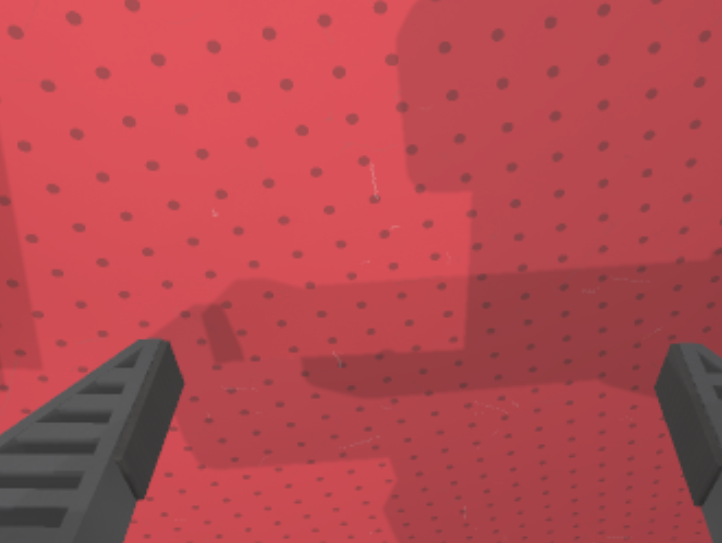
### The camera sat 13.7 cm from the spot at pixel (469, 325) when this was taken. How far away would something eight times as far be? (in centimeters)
109.6 cm

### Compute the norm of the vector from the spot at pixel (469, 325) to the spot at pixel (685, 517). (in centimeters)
approximately 12.7 cm

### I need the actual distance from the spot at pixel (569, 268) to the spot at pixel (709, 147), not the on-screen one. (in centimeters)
approximately 3.5 cm

